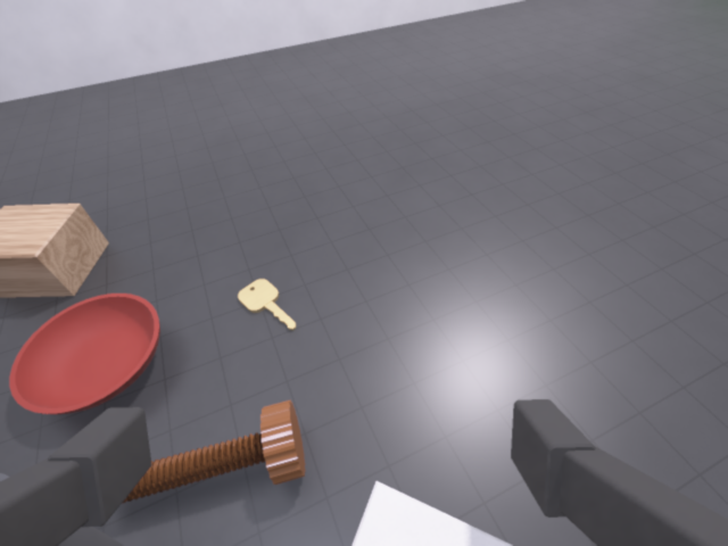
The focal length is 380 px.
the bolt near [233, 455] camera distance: 192 mm.
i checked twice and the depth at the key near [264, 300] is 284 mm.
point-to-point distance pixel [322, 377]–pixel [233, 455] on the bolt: 70 mm.
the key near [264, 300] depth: 284 mm.
